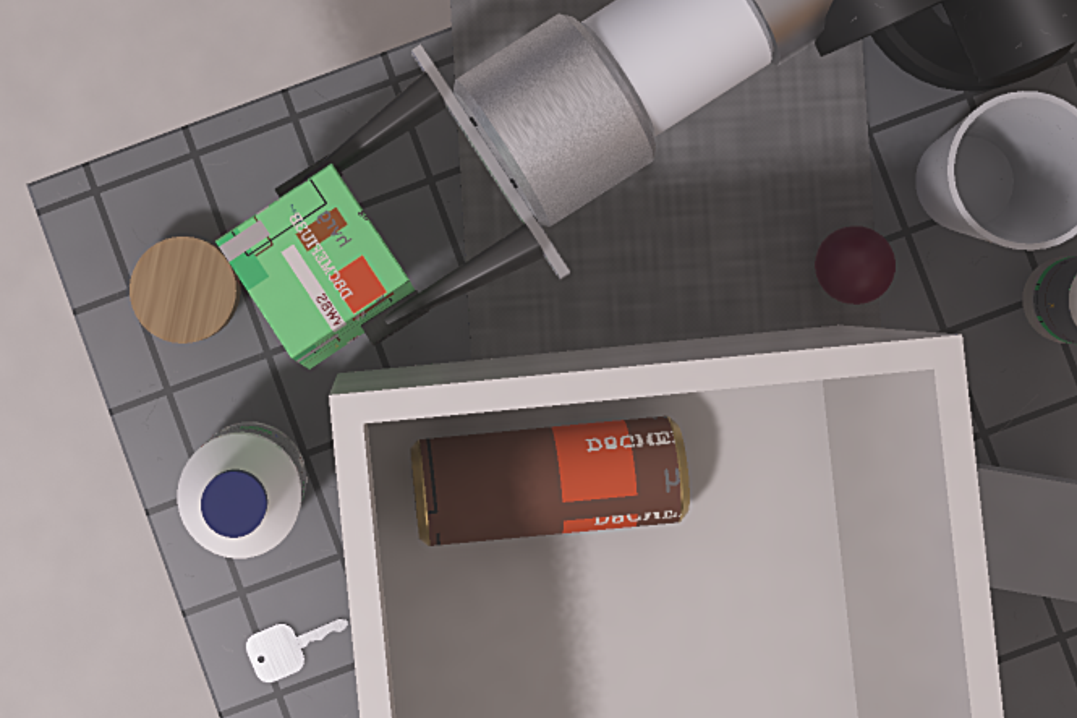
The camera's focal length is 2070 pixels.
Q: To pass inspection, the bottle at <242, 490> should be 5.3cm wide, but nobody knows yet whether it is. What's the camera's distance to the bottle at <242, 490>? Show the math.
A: True size ≈ 6.7 cm
Endpoints: (195, 539), (292, 441)
Apparent size = √((292 - 195)² + (539 - 441)²) = 138 px
Depth = focal length · true size / apparent size = 2070 · 6.7 / 138 = 100.5 cm
